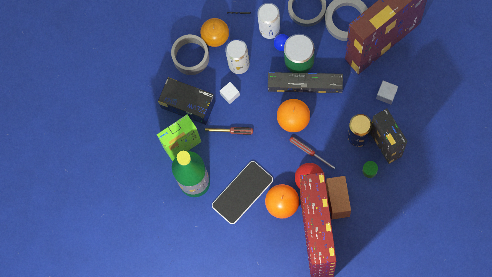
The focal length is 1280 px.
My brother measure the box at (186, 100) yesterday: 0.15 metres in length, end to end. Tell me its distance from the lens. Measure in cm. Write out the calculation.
Physical span: about 15.0 cm (your figure)
Opposite edges: (161, 91), (211, 110)
Span in the image = sqrt((211 - 161)^2 + (110 - 91)^2) = 53 px
Distance from the camera = focal length * physical span / span in the image = 1280 * 15.0 / 53 = 362.3 cm
